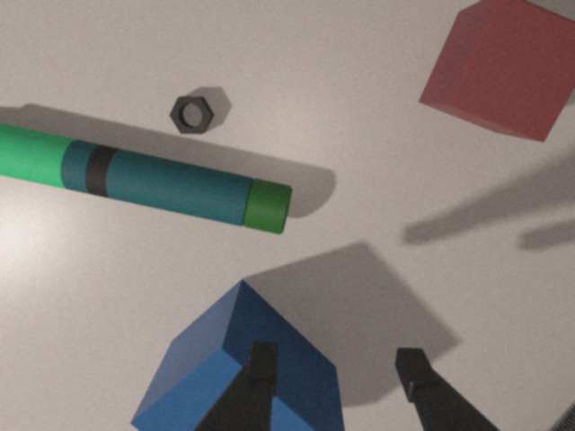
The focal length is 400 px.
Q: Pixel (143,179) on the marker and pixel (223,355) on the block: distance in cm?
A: roughly 6.3 centimeters
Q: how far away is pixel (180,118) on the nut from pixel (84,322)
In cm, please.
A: approx 10 centimeters
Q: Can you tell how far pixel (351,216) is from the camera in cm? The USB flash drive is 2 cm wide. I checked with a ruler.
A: Somewhere near 15.6 centimeters.
